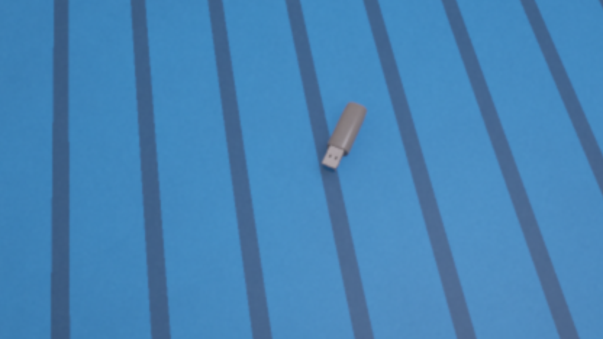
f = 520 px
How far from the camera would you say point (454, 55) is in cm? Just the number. 32
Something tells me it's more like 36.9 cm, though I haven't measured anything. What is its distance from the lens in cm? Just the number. 32
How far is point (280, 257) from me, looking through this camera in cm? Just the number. 27
